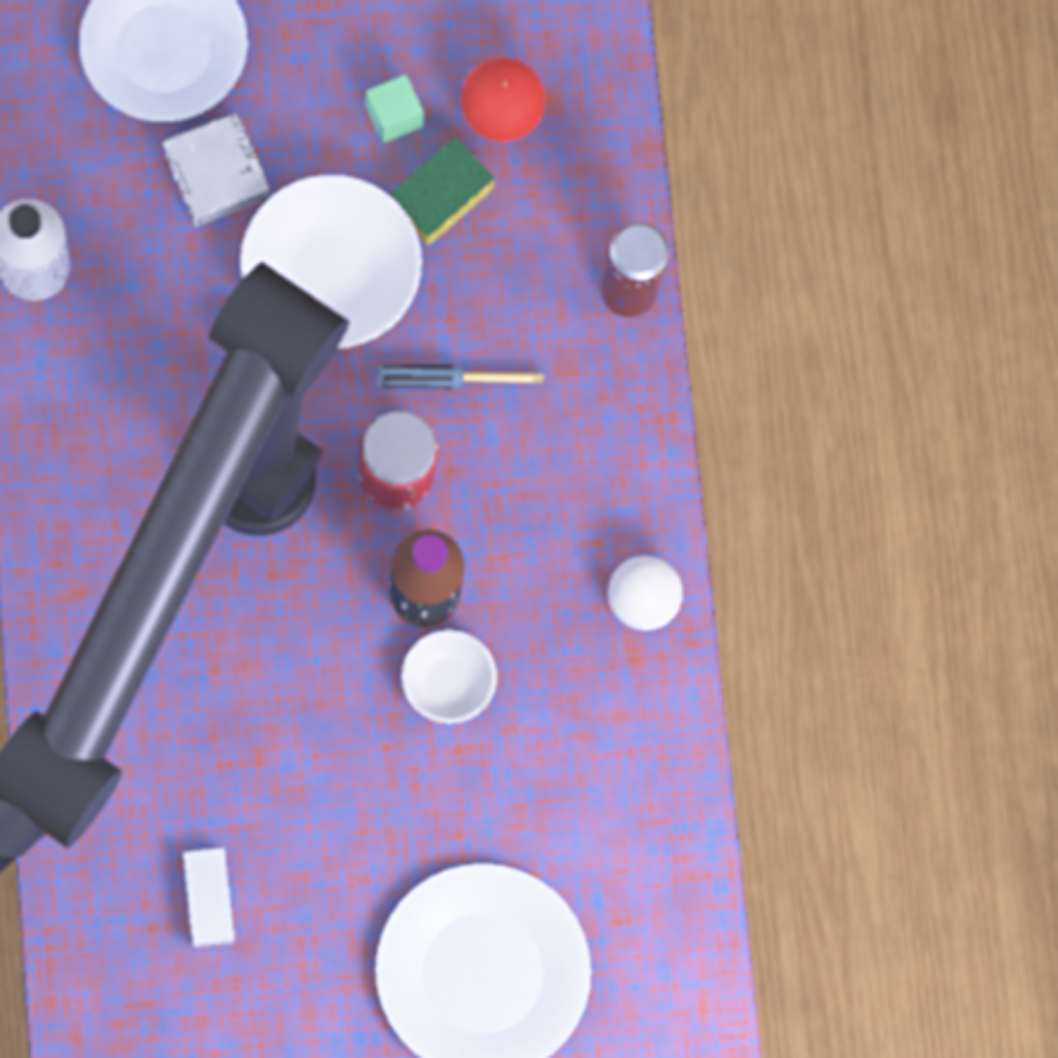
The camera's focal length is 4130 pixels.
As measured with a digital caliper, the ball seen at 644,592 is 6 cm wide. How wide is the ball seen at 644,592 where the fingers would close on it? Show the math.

Real span ~ 6.0 cm (as stated)
So the width is 6.0 cm.
